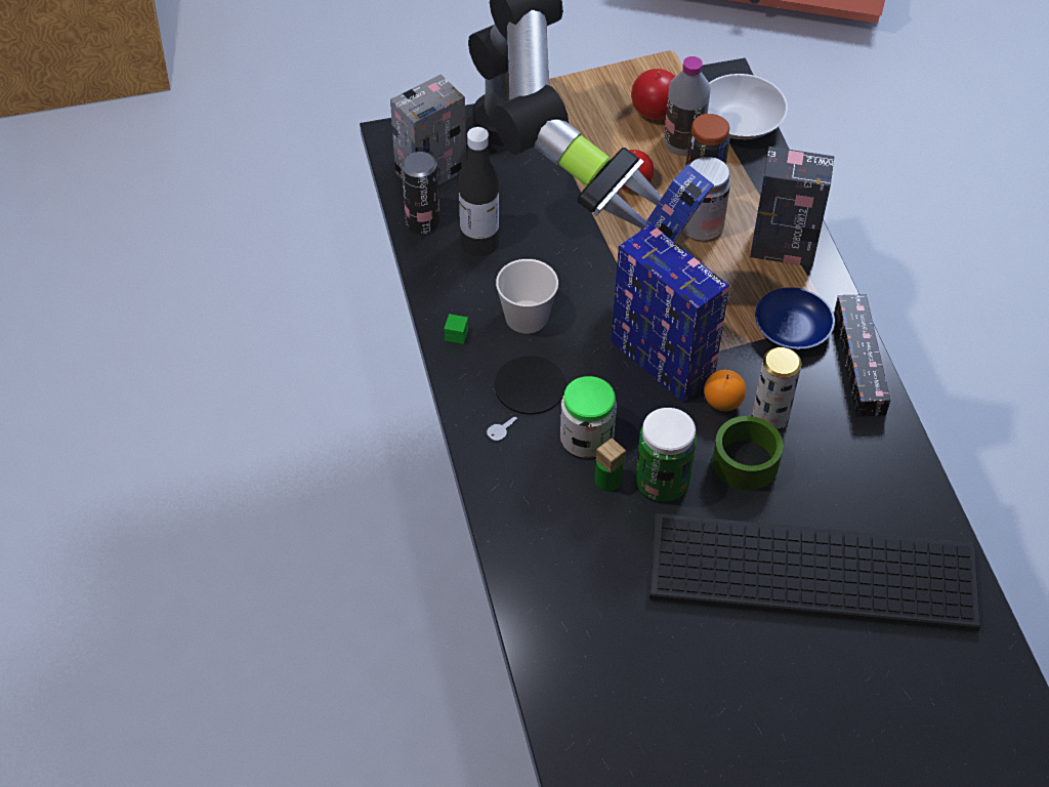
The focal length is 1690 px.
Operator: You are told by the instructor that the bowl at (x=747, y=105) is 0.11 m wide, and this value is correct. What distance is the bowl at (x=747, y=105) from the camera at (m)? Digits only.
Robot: 2.42
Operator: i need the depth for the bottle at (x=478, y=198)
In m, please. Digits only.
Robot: 2.16
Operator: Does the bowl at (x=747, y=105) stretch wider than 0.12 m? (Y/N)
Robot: N
